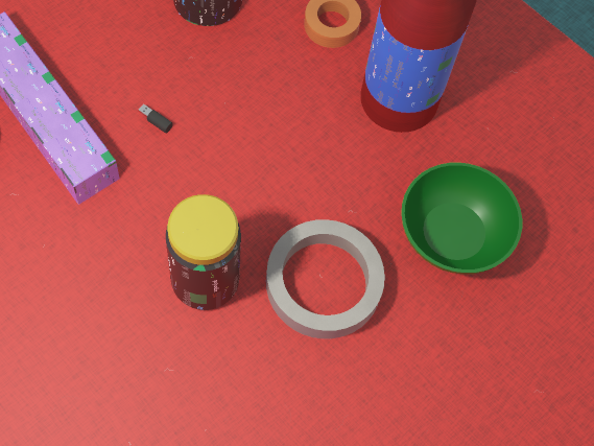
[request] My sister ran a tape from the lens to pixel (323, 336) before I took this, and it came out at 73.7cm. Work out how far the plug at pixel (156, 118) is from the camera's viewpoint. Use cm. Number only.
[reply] 78.7
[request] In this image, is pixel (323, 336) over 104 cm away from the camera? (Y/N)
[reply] N
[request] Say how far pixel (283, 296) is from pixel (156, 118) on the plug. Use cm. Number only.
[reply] 16.3
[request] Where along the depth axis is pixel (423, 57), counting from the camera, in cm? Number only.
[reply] 71
